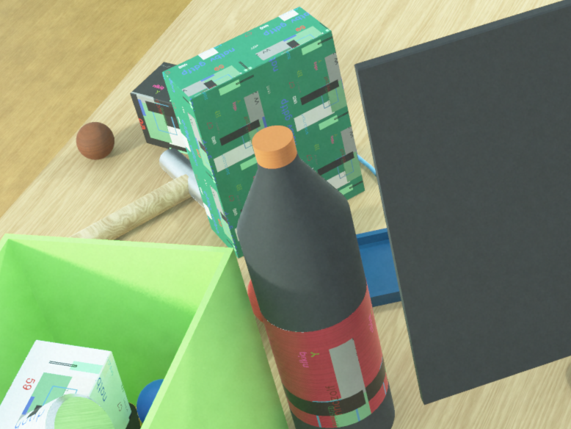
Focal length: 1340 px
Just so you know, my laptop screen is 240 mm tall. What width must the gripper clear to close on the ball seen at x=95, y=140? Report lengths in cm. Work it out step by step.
Distance ≈ 149.1 cm
Endpoints: (76, 141), (114, 141)
Apparent size = 114 − 76 = 38 px
Actual size = distance × apparent size ÷ focal length = 149.1 × 38 ÷ 1340 = 4.2 cm
